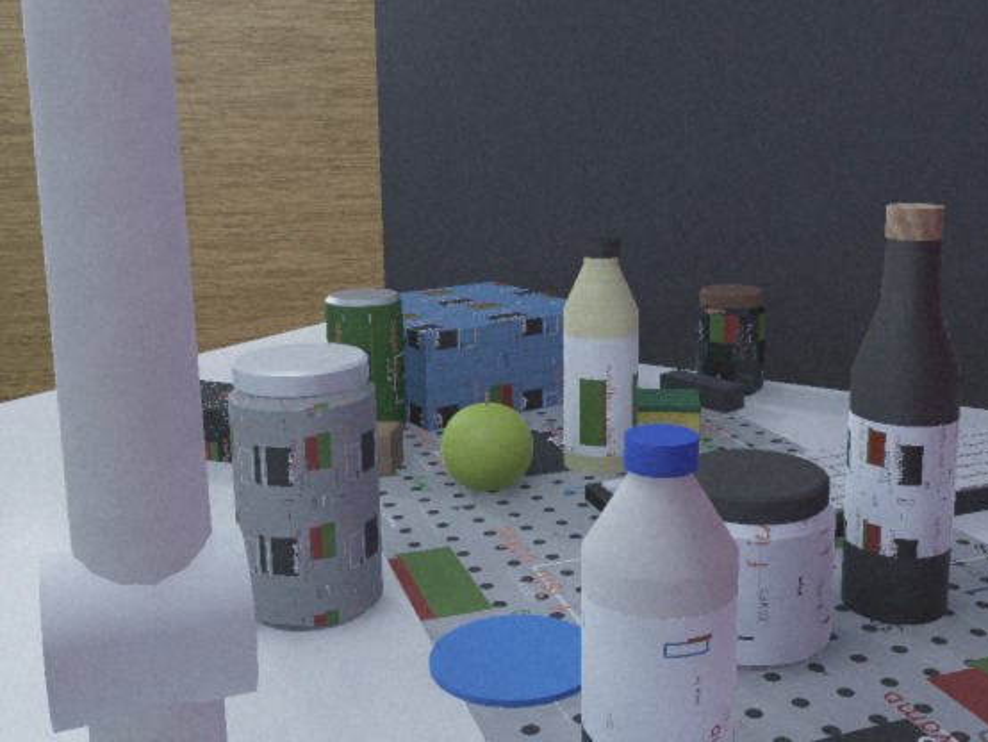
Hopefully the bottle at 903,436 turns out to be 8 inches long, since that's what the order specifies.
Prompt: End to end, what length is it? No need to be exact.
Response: 9 inches

